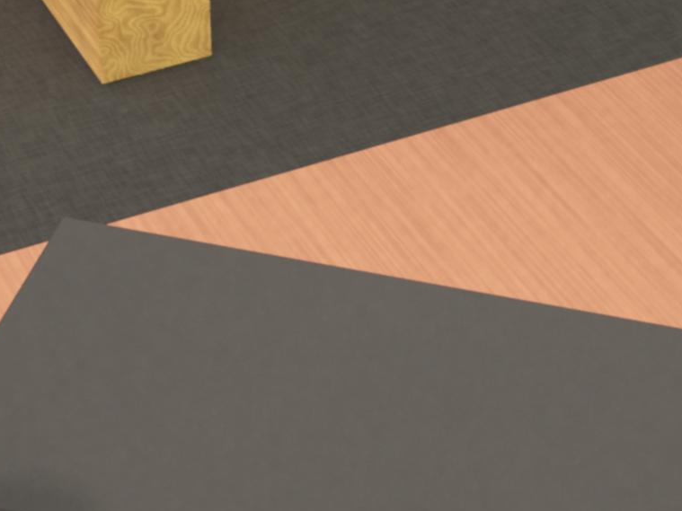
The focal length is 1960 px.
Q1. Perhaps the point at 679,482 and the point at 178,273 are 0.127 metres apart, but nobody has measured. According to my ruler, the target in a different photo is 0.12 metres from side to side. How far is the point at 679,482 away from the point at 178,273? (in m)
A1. Approximately 0.116 metres.

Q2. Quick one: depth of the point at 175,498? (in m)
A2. Approximately 0.366 metres.

